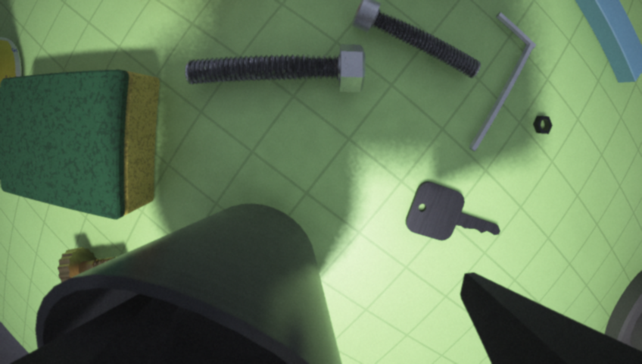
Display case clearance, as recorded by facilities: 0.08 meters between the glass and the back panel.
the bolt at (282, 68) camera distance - 0.13 meters.
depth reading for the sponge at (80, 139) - 0.11 meters.
